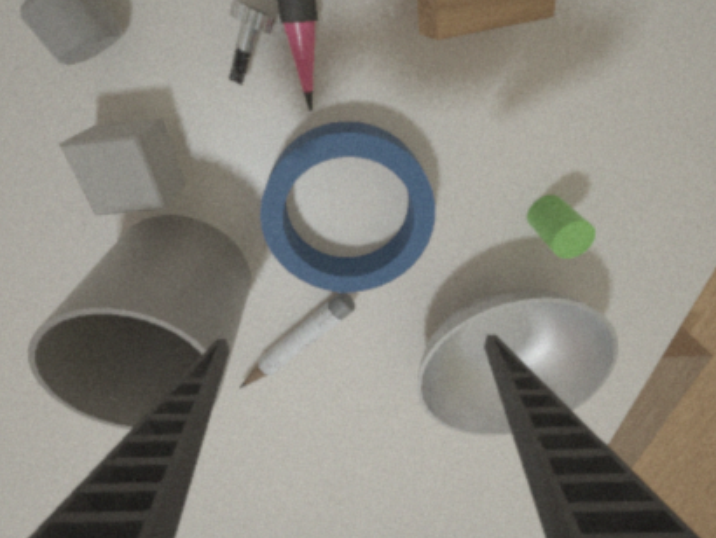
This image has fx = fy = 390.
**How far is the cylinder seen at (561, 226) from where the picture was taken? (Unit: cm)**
22.5 centimetres

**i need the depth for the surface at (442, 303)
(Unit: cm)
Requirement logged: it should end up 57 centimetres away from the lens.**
29.7 centimetres

